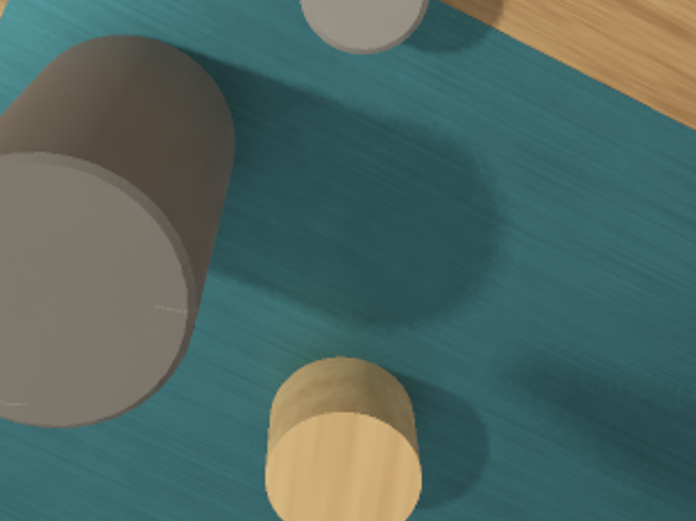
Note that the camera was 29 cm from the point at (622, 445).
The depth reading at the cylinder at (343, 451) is 26 cm.
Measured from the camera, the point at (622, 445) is 29 cm away.
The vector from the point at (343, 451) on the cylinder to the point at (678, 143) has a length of 10 cm.
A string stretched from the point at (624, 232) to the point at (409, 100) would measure 6 cm.
